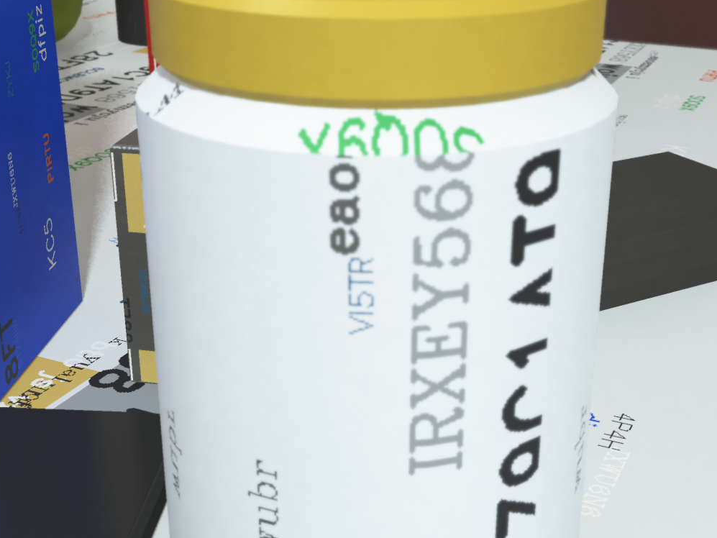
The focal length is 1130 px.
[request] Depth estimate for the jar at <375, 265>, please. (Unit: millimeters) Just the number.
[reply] 160
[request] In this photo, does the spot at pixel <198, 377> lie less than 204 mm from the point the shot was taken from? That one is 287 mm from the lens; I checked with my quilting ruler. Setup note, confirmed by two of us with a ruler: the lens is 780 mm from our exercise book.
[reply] no
